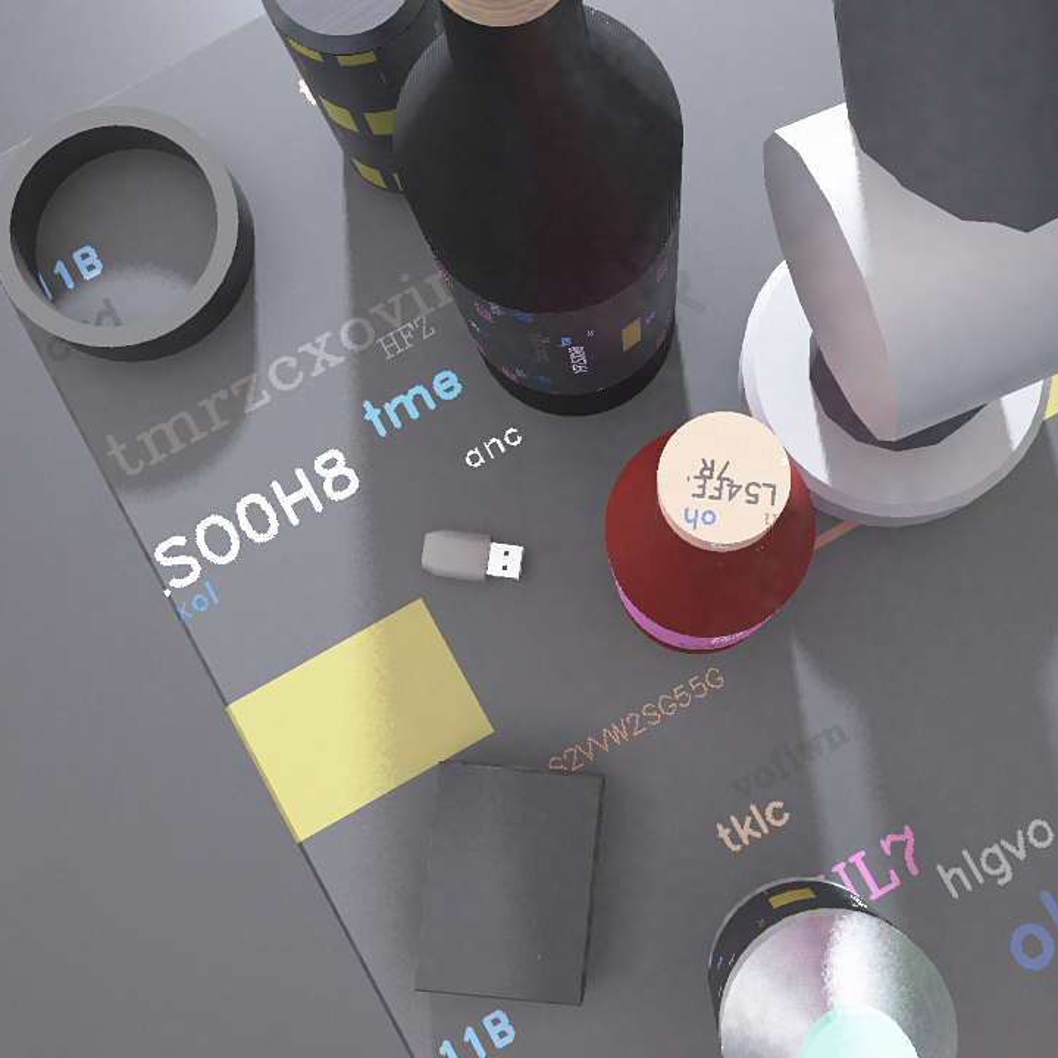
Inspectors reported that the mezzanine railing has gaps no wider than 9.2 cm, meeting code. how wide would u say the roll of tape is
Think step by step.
Distance ≈ 58.0 cm
Opposite edges: (29, 142), (215, 328)
Span in the image = √((215 - 29)² + (328 - 142)²) = 263 px
Focal length ≈ 1580 px
Real span = distance · span in the image / focal length = 58.0 · 263 / 1580 = 9.7 cm
